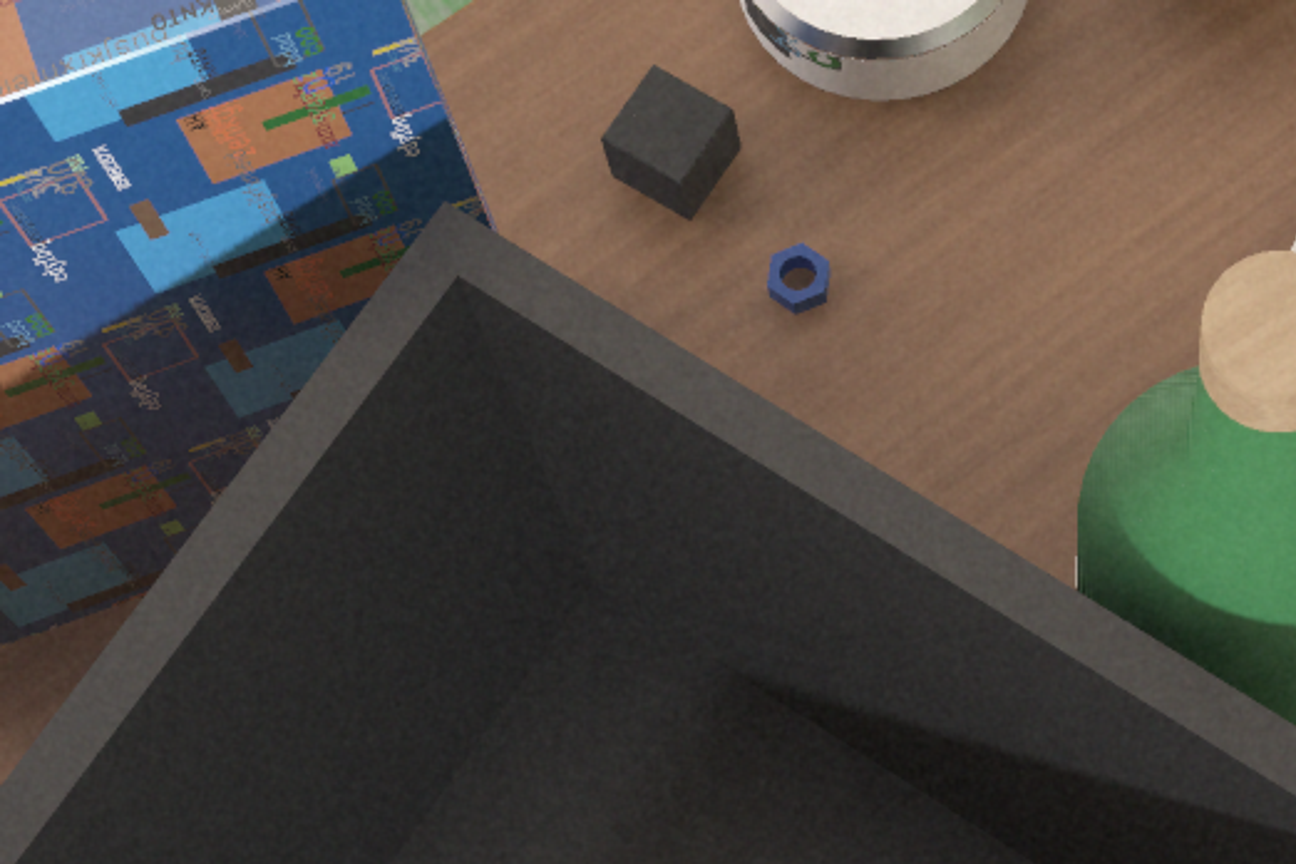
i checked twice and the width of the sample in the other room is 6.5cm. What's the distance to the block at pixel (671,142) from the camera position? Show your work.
Real size ≈ 3.2 cm
Endpoints: (623, 110), (720, 174)
Size in the image = √((720 - 623)² + (174 - 110)²) = 116 px
Focal length ≈ 3470 px
Distance from the camera = focal length × real size / size in the image = 3470 × 3.2 / 116 = 95.7 cm
